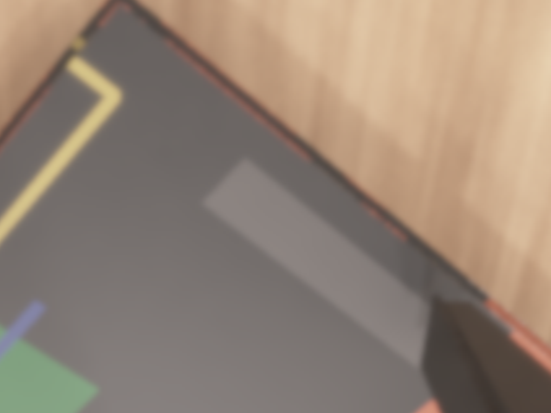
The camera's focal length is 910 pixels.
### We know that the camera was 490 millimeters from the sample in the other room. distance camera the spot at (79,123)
99 millimeters.

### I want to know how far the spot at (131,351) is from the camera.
113 millimeters.

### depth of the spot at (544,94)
117 millimeters.

